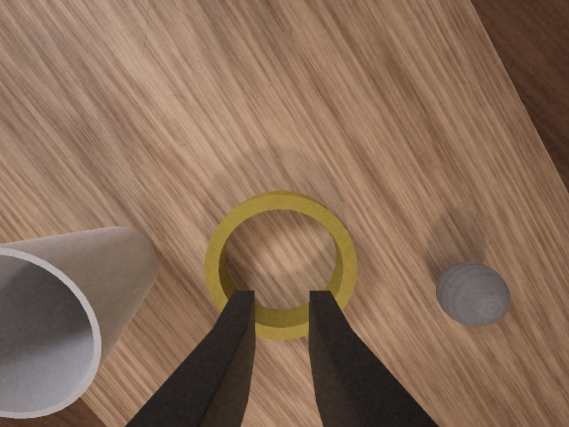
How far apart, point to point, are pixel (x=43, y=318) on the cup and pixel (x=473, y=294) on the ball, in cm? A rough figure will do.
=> approx. 25 cm
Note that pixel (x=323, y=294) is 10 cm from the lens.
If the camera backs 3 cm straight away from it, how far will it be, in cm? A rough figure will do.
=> 13 cm
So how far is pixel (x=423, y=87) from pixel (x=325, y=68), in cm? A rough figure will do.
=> approx. 6 cm
